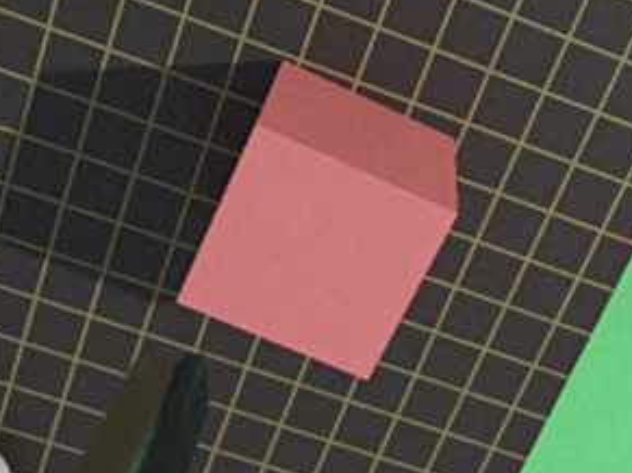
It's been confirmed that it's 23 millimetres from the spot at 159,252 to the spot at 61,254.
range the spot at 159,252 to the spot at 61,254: 23 millimetres
